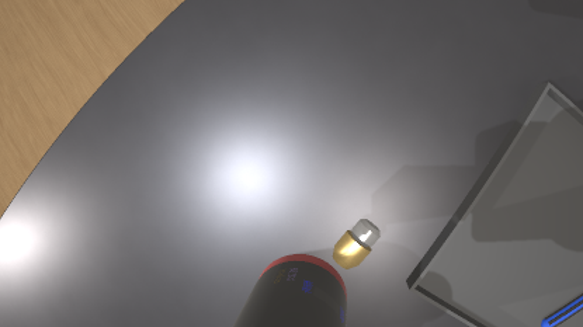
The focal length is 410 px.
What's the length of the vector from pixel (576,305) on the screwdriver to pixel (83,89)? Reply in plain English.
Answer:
Just about 132.4 centimeters.
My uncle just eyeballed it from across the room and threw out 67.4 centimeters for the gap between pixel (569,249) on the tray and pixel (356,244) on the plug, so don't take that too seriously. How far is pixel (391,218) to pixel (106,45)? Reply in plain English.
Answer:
Straight line: 116 centimeters.
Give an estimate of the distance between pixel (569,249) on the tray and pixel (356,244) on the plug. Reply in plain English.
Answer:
Somewhere around 17 centimeters.
